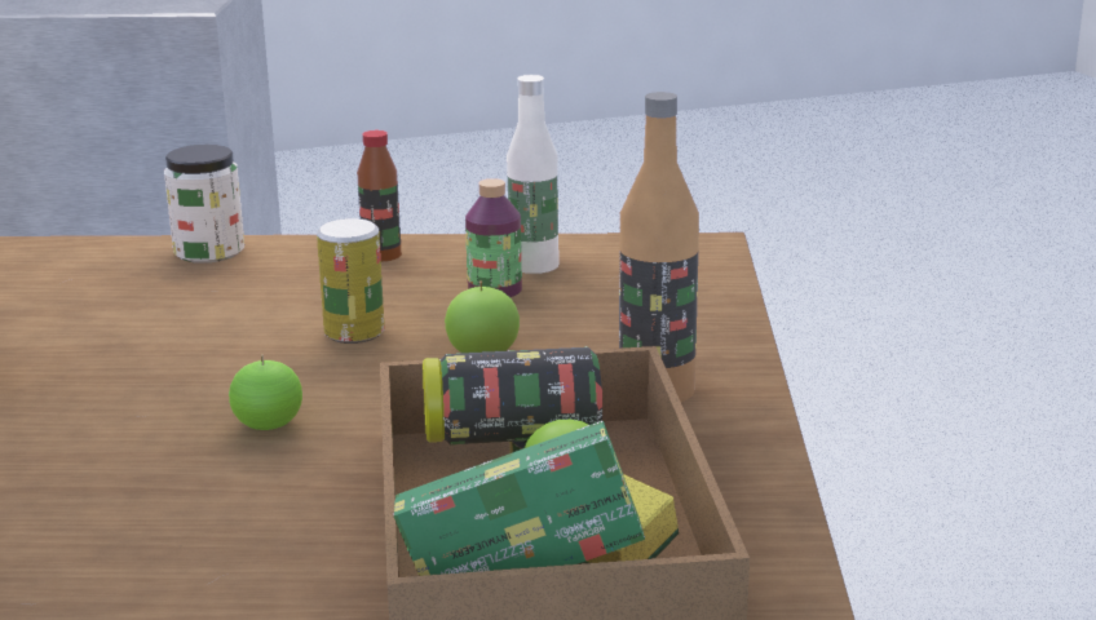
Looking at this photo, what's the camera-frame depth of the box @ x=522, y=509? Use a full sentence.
The box @ x=522, y=509 has a depth from the camera of 111.2 cm.
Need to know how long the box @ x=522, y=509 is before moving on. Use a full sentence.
The overall length of the box @ x=522, y=509 works out to 16.4 cm.
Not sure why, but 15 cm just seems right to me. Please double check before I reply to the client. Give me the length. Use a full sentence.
Along its longest axis, the box @ x=522, y=509 measures 16.4 cm.
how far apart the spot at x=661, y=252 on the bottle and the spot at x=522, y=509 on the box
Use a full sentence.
The direct distance between the spot at x=661, y=252 on the bottle and the spot at x=522, y=509 on the box works out to 41 cm.
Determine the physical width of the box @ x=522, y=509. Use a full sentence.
For the box @ x=522, y=509, the width is 8.3 cm.
